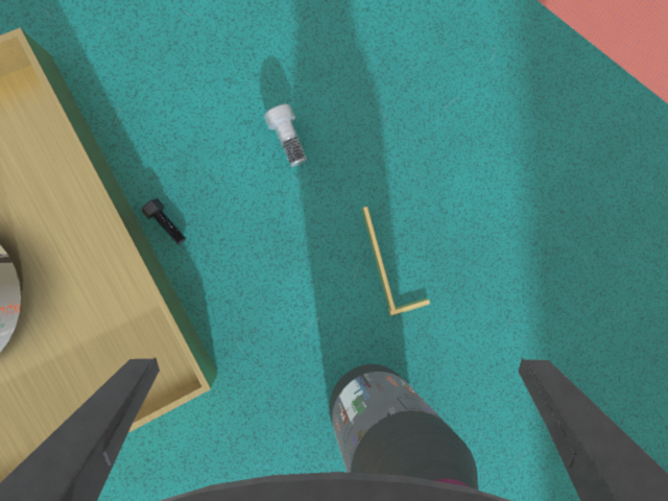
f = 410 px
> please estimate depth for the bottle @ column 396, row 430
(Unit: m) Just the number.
0.154
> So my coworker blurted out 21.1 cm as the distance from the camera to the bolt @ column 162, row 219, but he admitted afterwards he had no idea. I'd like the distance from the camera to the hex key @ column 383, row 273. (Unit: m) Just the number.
0.234
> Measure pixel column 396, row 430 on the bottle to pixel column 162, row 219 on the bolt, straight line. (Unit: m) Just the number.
0.152
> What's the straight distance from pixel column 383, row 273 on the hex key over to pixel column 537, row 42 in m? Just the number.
0.169
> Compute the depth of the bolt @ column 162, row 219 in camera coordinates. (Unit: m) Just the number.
0.214
